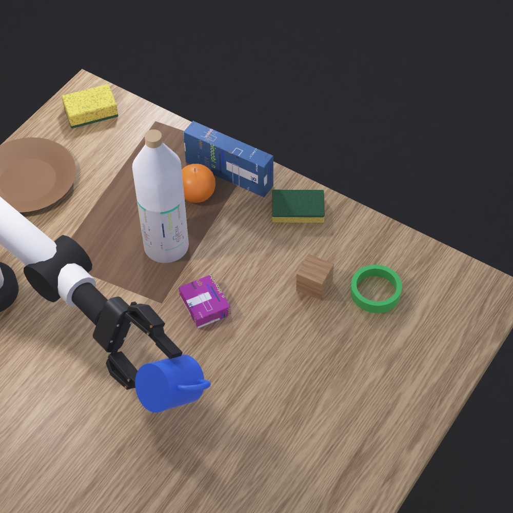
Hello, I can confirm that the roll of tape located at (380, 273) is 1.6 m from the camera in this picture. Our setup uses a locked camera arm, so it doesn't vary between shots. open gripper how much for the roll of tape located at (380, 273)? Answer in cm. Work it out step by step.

Depth = 160.0 cm (your figure)
Opposite edges: (351, 285), (400, 292)
Span in pixels = √((400 − 351)² + (292 − 285)²) = 49 px
Focal length ≈ 1130 px
Physical span = depth × span in pixels / focal length = 160.0 × 49 / 1130 = 6.9 cm
